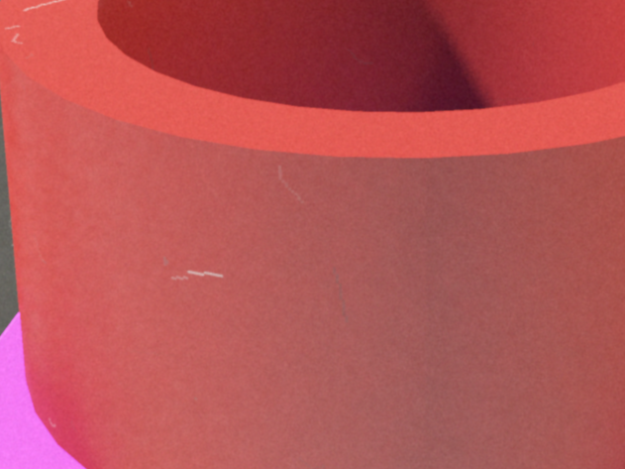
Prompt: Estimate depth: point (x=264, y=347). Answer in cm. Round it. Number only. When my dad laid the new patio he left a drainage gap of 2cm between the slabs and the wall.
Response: 23

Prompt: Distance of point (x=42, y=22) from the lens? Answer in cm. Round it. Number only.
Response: 26

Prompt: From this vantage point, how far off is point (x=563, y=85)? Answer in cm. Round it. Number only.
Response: 30

